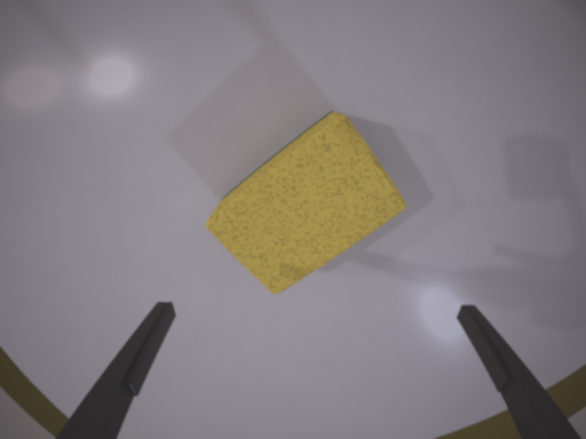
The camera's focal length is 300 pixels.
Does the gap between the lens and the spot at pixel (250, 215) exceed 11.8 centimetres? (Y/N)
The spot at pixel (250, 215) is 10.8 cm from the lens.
N.
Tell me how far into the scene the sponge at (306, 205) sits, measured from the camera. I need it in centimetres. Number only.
10.6
